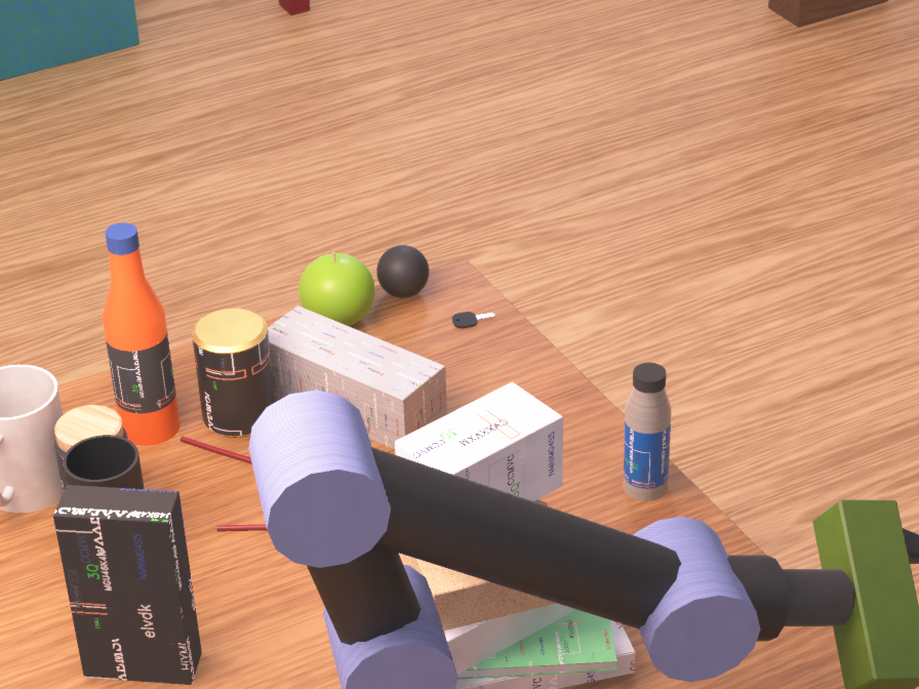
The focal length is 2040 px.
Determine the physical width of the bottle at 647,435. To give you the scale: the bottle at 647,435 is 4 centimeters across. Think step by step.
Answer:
Real size = 4.0 cm (your figure)
Answer: 4.0 cm
